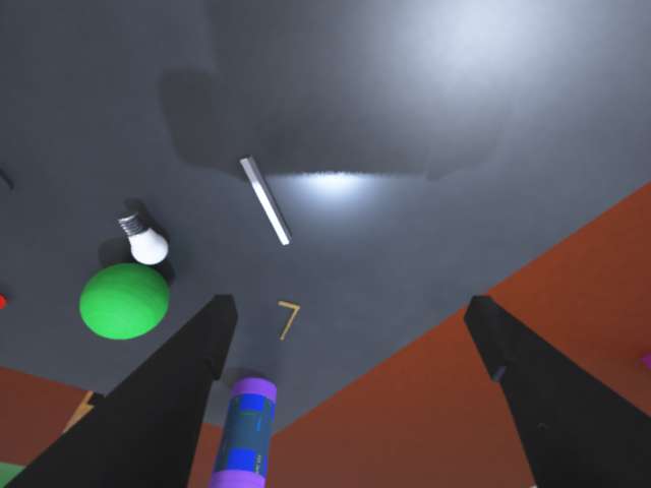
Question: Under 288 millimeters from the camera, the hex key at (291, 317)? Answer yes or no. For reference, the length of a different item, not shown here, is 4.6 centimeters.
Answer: yes

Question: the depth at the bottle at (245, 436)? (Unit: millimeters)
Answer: I'd estimate 247 millimeters.

